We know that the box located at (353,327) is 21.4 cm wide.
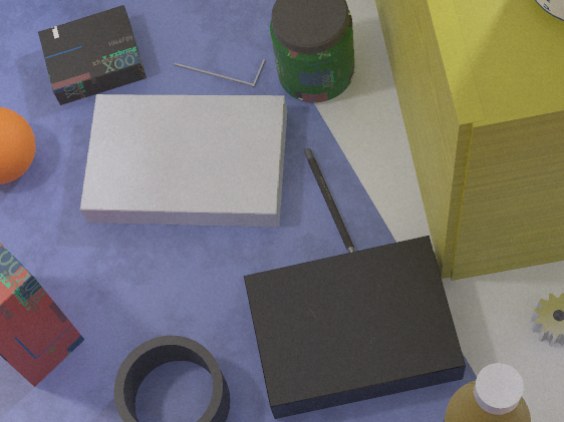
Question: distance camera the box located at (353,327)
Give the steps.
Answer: Physical size = 21.4 cm (from the question)
Opposite edges: (258, 347), (447, 306)
Size in the image = √((447 - 258)² + (347 - 306)²) = 193 px
Focal length ≈ 1140 px
Distance from the camera = focal length · physical size / size in the image = 1140 · 21.4 / 193 = 126.4 cm
